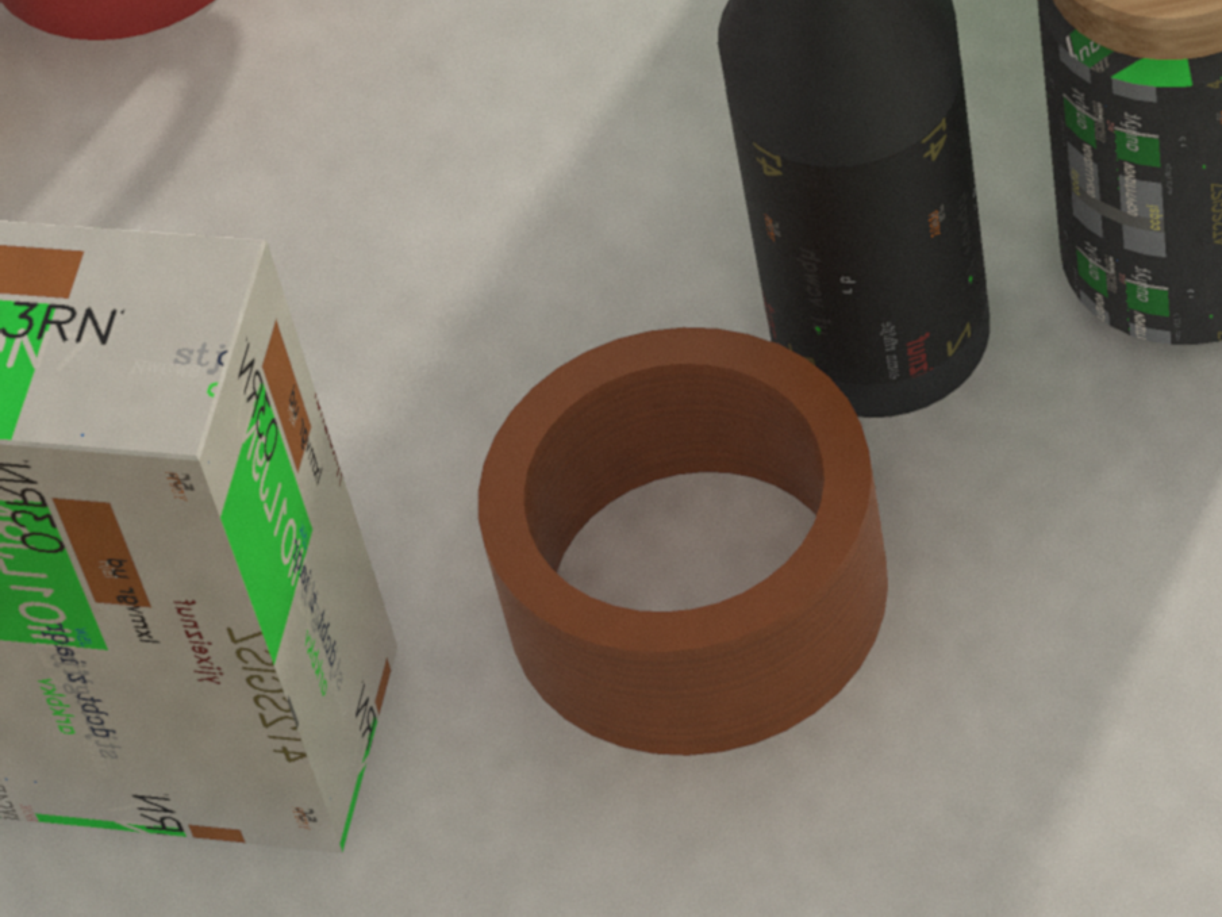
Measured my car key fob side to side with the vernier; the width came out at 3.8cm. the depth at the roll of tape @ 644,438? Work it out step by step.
Real size ≈ 9.7 cm
Edges: (496, 588), (875, 494)
Size in pixels = √((875 - 496)² + (588 - 494)²) = 390 px
Focal length ≈ 4380 px
Distance from the camera = focal length · real size / size in pixels = 4380 · 9.7 / 390 = 108.9 cm
